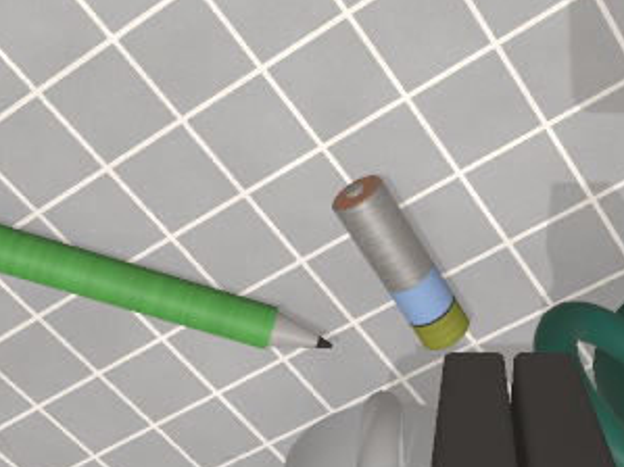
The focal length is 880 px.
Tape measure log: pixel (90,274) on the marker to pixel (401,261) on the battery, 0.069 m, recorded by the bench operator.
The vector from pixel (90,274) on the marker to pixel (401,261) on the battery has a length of 0.069 m.
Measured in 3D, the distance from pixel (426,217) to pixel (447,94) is 0.03 m.
